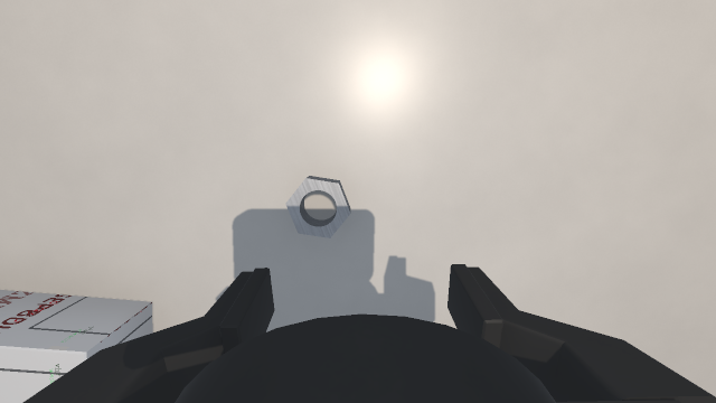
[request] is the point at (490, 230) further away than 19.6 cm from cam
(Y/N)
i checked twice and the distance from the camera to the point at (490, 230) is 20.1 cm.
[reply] Y
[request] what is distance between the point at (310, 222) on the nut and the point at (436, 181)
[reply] ~8.4 cm
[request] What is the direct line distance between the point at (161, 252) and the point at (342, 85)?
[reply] ~15.8 cm
